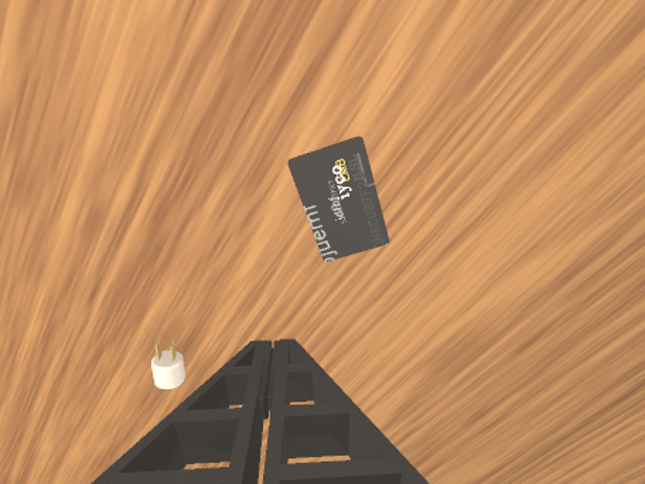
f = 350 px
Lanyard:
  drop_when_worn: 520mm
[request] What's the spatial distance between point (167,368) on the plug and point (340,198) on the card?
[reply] It's about 208mm.
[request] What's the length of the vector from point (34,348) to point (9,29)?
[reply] It comes to 261mm.
